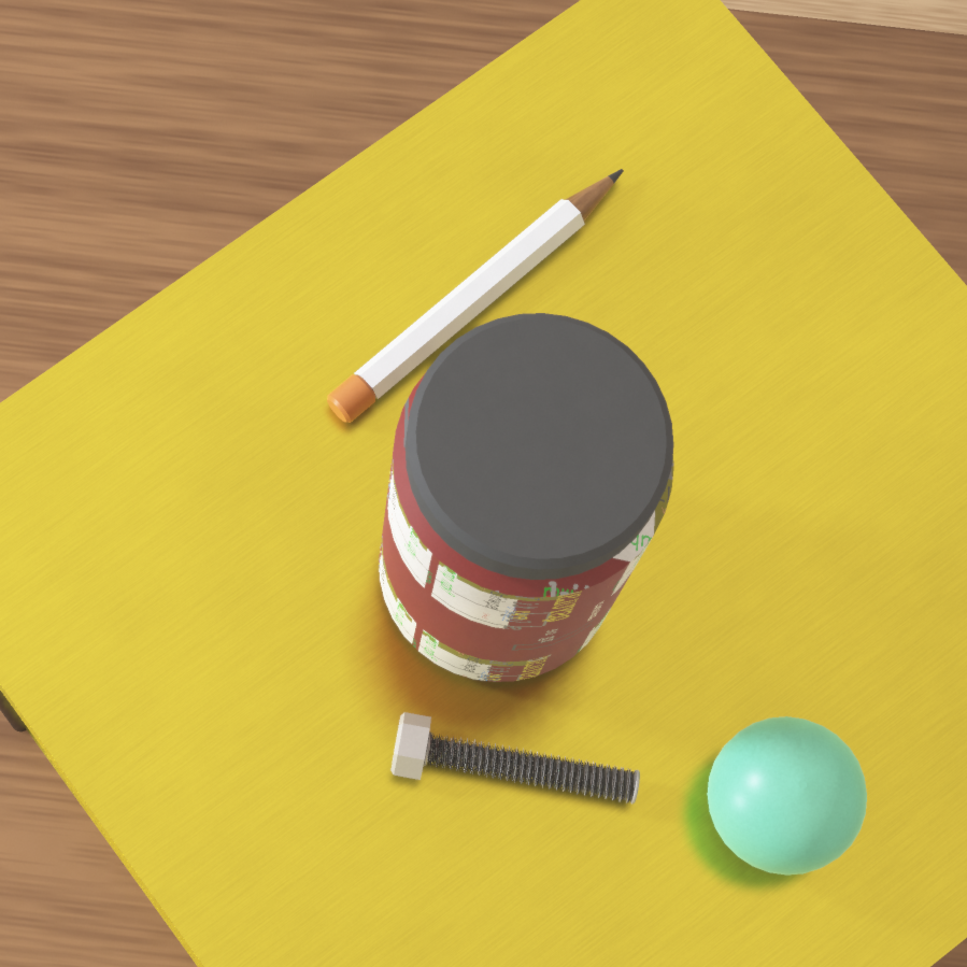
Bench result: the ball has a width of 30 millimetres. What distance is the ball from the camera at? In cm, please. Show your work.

Real size: about 3.0 cm (from the question)
Edge pixels: (731, 740), (844, 852)
Size in pixels = sqrt((844 - 731)^2 + (852 - 740)^2) = 159 px
Focal length: about 2390 px
Distance = focal length * real size / size in pixels = 2390 * 3.0 / 159 = 45.1 cm
